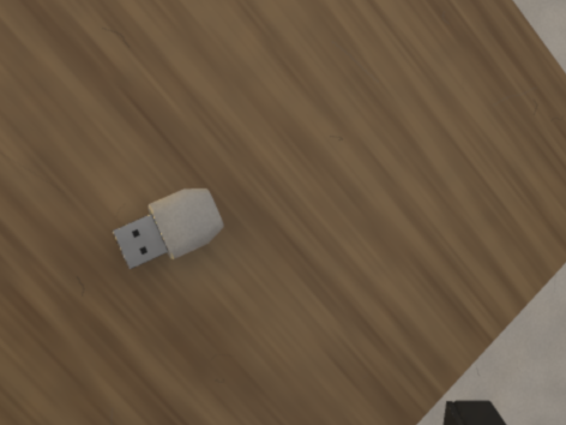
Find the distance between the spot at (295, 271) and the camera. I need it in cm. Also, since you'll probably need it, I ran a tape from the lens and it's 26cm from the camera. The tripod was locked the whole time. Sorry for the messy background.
The camera is 26 cm from the spot at (295, 271).
